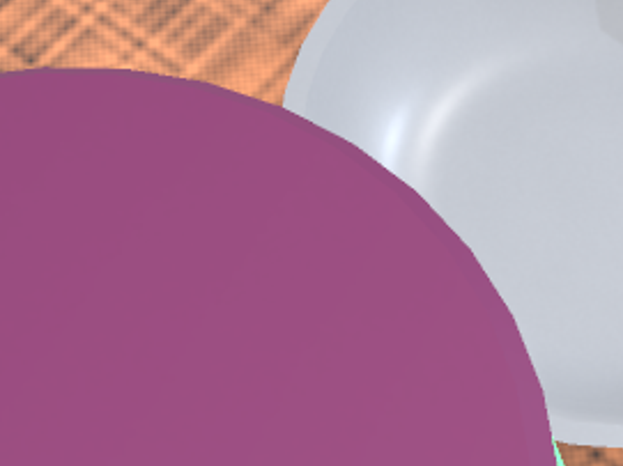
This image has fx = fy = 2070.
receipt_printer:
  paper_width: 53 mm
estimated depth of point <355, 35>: 280 mm.
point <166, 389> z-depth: 140 mm.
